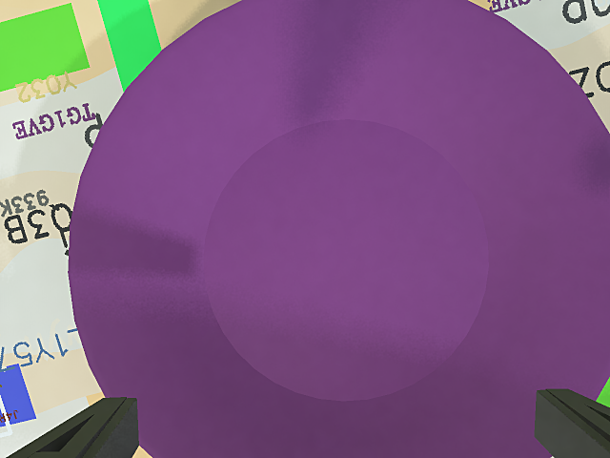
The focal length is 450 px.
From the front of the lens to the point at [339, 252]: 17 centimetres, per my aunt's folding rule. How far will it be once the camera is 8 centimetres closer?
9 centimetres
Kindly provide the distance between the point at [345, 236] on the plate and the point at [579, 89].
8.9 centimetres
